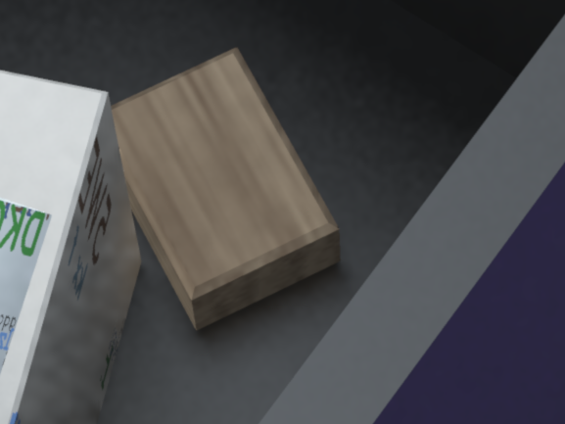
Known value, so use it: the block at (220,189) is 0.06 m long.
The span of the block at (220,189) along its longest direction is 0.06 m.
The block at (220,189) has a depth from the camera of 0.763 m.
